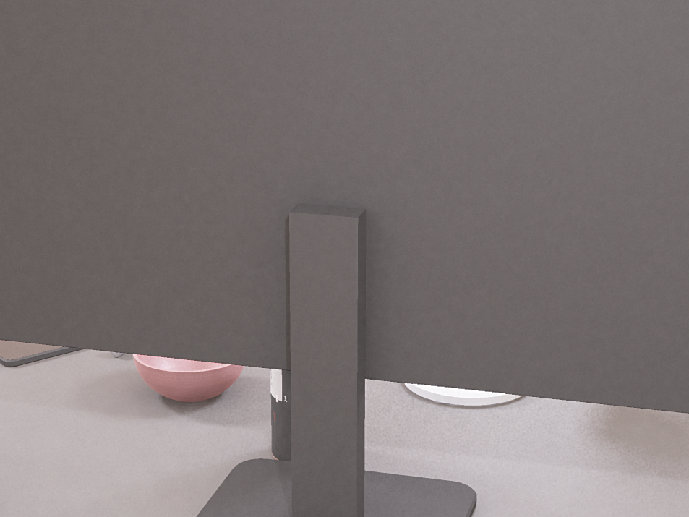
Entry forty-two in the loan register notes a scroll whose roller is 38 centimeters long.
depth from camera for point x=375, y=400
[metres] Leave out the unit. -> 1.62
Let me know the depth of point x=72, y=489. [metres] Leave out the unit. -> 1.44
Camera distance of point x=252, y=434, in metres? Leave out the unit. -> 1.55
